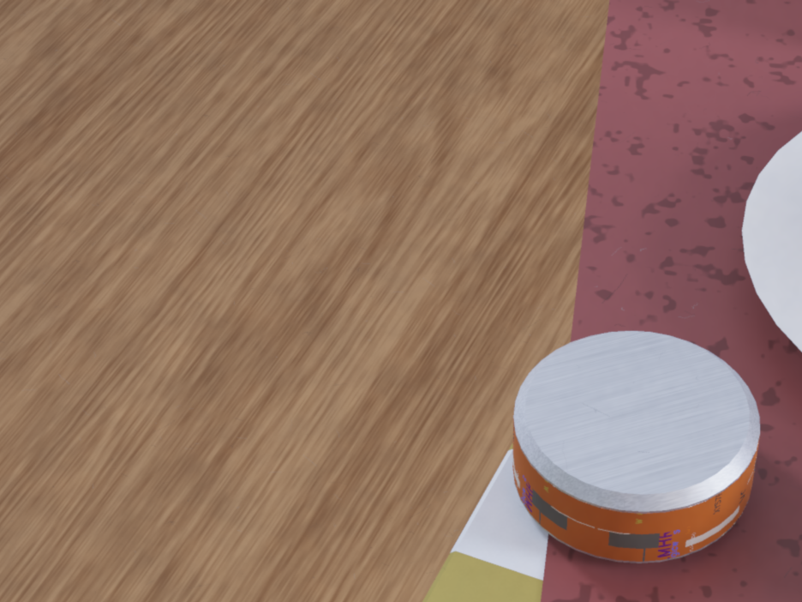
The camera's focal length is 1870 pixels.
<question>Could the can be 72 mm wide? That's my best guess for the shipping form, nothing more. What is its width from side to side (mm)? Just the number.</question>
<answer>82</answer>
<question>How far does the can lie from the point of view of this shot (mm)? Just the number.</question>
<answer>628</answer>
